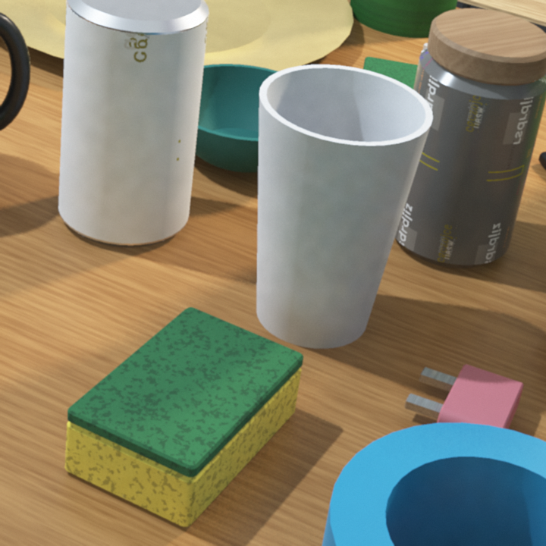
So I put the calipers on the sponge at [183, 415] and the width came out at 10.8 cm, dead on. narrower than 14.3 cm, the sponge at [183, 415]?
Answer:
yes
